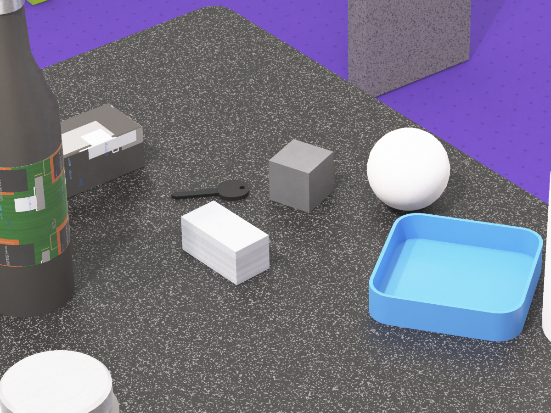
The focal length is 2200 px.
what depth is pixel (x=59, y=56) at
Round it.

2.9 m

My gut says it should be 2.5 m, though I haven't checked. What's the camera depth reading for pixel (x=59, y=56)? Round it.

2.9 m

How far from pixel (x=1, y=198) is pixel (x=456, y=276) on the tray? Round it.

0.3 m

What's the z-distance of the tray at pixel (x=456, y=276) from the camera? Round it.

1.4 m

